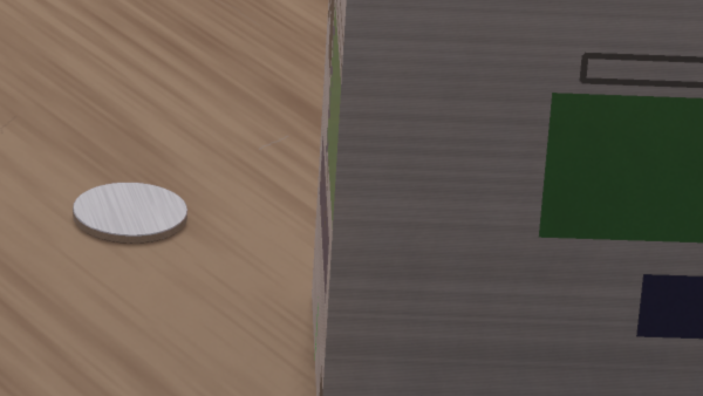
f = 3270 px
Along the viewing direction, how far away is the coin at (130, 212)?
0.673 m
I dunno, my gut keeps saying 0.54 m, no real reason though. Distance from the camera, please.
0.673 m
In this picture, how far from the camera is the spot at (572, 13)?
0.557 m
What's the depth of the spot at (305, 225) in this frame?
0.676 m
